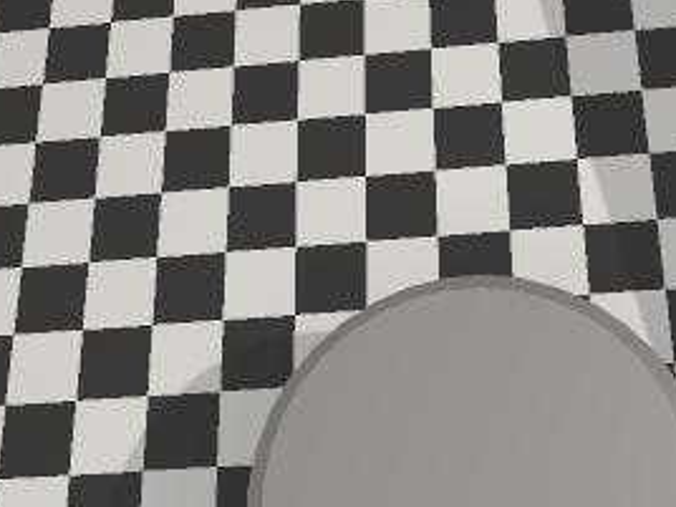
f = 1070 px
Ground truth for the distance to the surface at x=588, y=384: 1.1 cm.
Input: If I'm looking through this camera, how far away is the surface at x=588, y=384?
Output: That 1.1 cm doesn't fit this picture. I'd estimate 19 cm.
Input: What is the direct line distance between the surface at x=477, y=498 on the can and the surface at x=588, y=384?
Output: roughly 2.8 cm
